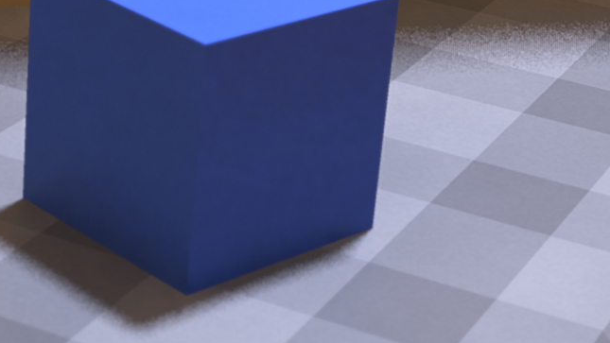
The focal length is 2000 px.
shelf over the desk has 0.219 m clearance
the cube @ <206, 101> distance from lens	0.246 m.
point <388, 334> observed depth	0.252 m.
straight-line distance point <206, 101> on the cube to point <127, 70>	0.014 m.
